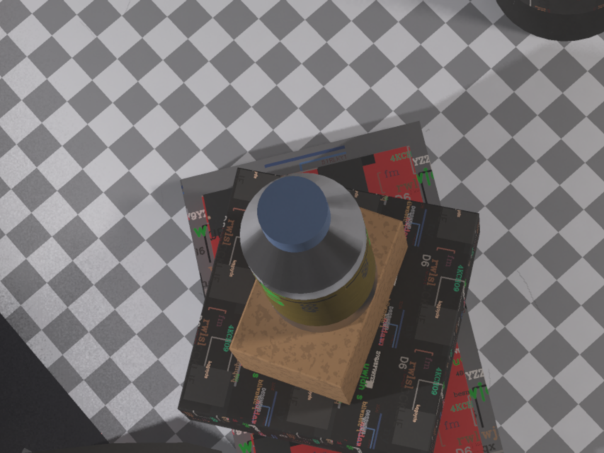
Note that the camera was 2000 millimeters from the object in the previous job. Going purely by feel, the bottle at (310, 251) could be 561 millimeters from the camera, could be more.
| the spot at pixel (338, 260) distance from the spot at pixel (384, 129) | 228 millimeters |
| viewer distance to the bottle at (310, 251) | 728 millimeters |
